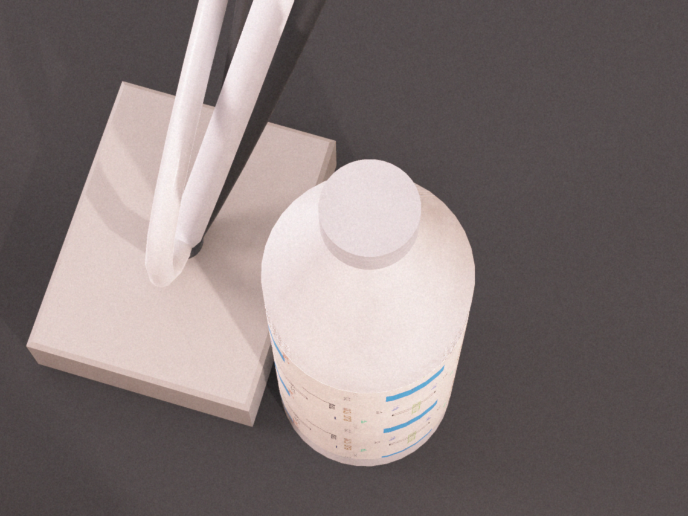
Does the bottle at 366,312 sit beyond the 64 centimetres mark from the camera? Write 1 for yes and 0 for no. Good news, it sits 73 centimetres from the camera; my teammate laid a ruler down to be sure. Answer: 1
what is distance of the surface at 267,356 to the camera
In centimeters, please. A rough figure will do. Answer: 93
